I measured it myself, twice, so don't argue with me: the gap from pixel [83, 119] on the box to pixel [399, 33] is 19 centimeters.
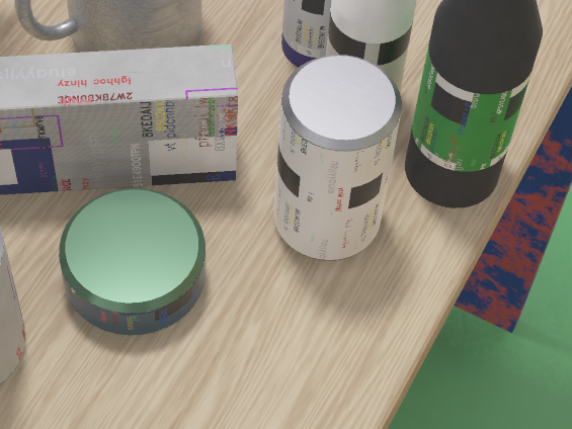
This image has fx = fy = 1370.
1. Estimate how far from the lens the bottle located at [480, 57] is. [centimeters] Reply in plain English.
It's 72.1 centimeters away.
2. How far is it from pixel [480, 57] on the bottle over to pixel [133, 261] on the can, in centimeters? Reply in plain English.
I get 22.2 centimeters.
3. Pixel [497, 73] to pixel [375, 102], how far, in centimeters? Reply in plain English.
6.7 centimeters
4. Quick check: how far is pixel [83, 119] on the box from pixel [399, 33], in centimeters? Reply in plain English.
Using the given value, 19 centimeters.
